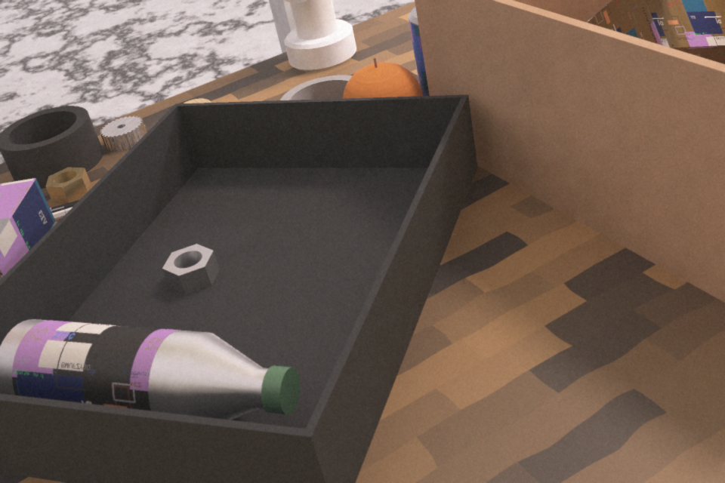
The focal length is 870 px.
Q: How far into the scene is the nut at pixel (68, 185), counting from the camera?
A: 35.1 inches.
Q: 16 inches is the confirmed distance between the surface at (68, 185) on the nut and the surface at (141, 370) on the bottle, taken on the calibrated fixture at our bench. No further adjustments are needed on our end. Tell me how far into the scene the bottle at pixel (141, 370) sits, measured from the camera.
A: 22.4 inches.
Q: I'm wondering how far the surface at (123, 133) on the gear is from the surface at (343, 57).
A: 11.3 inches.
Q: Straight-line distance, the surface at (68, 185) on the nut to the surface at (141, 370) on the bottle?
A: 16 inches.
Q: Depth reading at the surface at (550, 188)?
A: 29.1 inches.
